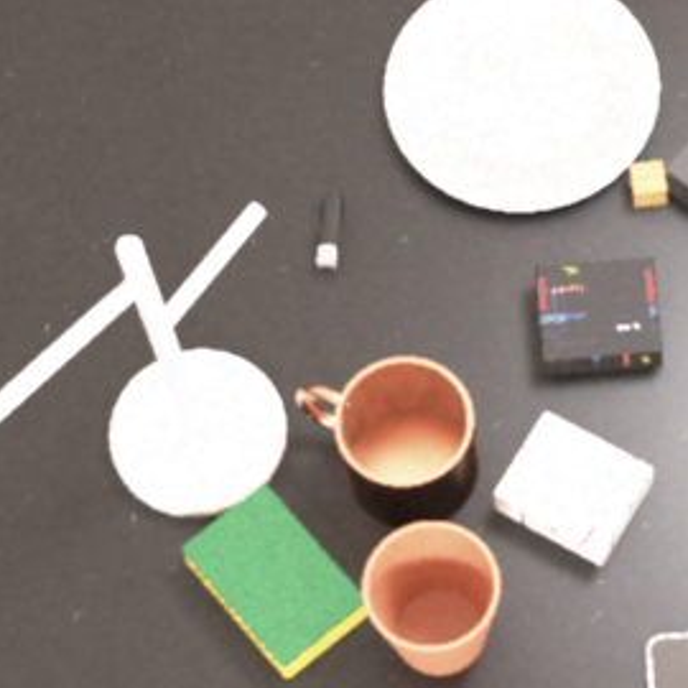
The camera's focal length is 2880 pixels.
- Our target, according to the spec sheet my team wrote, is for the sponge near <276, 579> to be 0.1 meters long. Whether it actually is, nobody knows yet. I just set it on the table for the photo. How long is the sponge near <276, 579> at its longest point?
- It's about 0.11 meters long.
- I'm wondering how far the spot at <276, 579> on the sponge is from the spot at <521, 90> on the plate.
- I get 0.41 meters.
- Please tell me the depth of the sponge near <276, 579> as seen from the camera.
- The depth is 1.91 meters.
